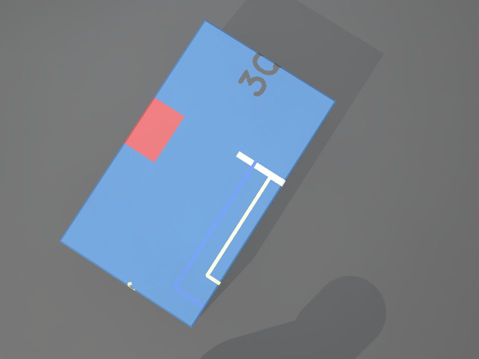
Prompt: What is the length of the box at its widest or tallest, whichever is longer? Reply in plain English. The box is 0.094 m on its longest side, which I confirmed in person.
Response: The span of the box along its longest direction is 0.094 m.

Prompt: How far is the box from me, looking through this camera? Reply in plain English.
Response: The distance from the camera to the box is 0.255 m.

